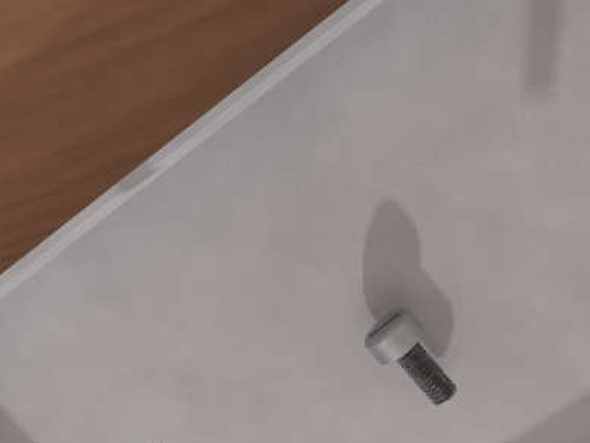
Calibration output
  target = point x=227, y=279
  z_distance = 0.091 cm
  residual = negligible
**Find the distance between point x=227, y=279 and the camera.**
It looks closer to 21.5 cm, so I'd double-check that 0.091 cm.

